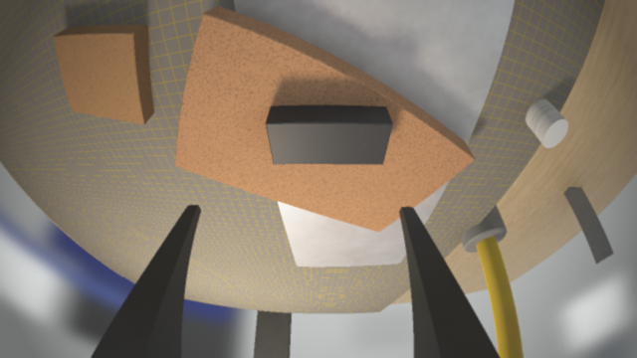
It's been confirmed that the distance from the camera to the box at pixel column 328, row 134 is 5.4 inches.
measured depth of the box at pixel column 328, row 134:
5.4 inches
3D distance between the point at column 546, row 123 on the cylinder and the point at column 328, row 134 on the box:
7.4 inches
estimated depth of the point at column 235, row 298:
25.7 inches
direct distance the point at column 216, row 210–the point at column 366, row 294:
18.1 inches
